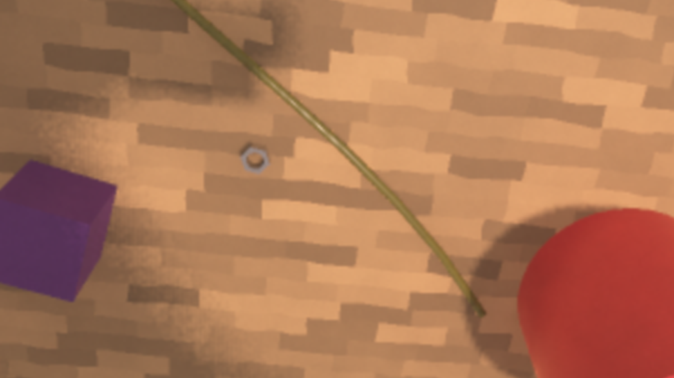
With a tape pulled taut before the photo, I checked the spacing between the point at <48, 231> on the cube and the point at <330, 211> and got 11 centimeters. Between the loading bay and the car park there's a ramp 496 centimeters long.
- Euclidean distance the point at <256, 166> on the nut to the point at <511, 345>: 15 centimeters.
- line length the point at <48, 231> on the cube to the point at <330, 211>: 11 centimeters.
